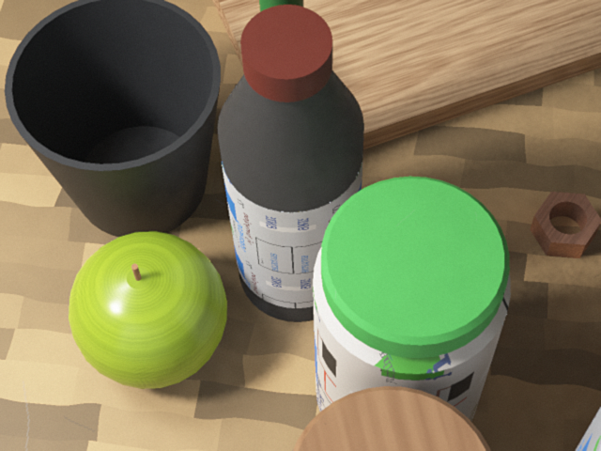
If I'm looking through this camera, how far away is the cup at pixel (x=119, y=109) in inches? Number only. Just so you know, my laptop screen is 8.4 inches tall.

21.9

